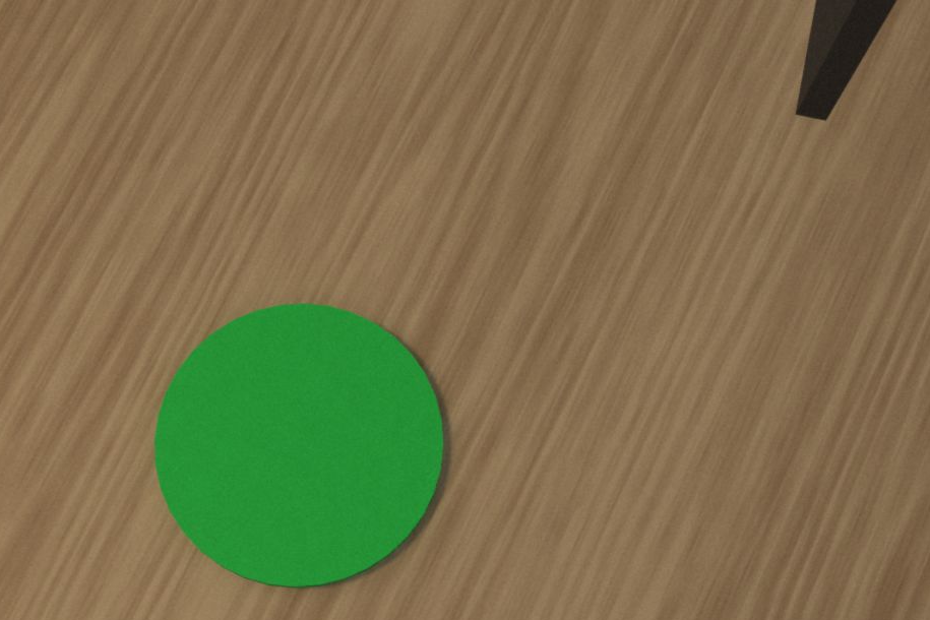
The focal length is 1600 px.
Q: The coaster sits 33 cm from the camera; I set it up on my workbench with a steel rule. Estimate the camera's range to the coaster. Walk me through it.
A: Distance from the camera ≈ 33.0 cm (your figure)
There's nothing to calculate: the depth is 33.0 cm.
